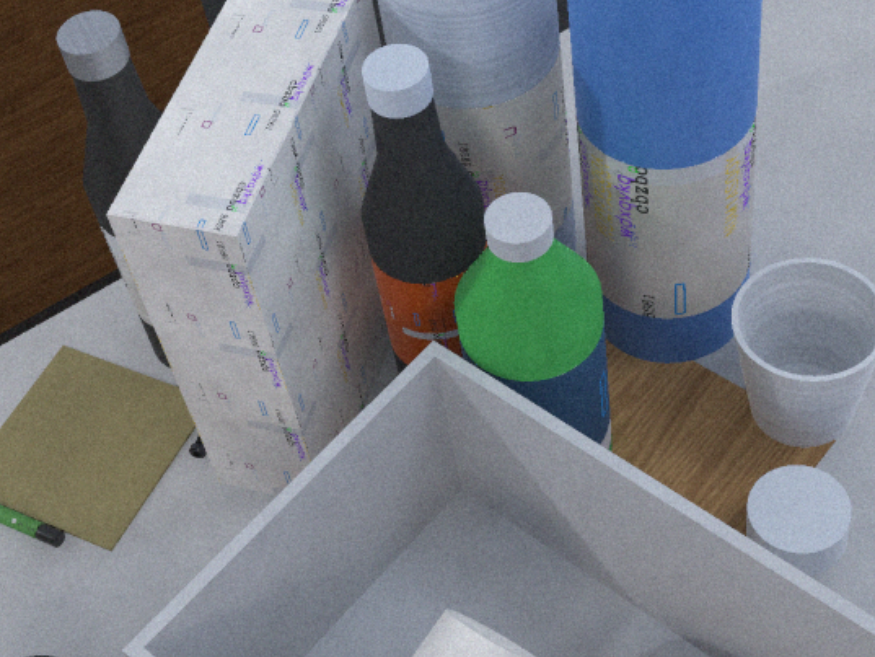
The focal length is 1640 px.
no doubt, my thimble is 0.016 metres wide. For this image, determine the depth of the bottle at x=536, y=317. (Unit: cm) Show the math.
Actual span: about 6.8 cm
Opposite edges: (458, 328), (604, 319)
Span in pixels = sqrt((604 - 458)^2 + (328 - 319)^2) = 146 px
Distance from the camera = focal length * actual span / span in pixels = 1640 * 6.8 / 146 = 76.4 cm
